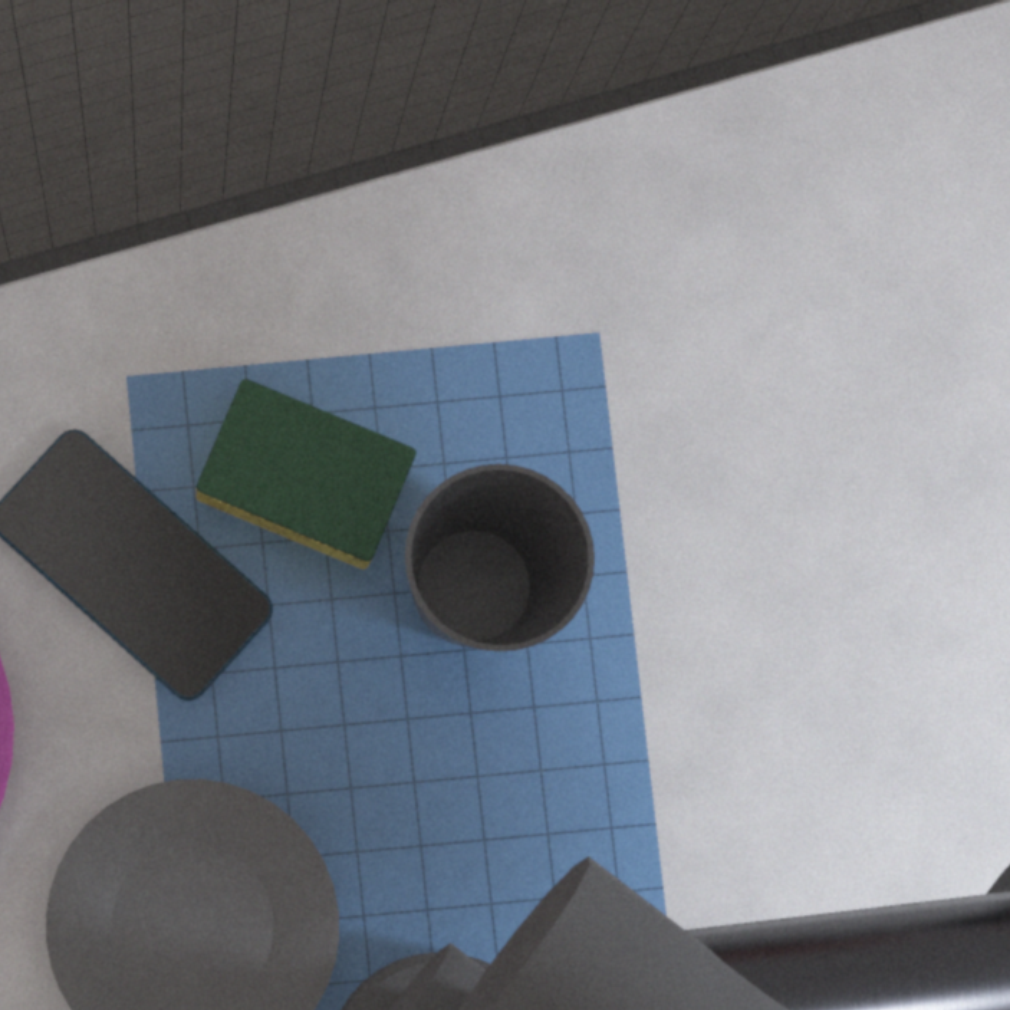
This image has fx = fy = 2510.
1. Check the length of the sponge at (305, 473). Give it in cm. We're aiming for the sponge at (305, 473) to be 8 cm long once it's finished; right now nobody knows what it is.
10
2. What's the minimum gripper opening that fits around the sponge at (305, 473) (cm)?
7
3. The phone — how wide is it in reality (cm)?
7
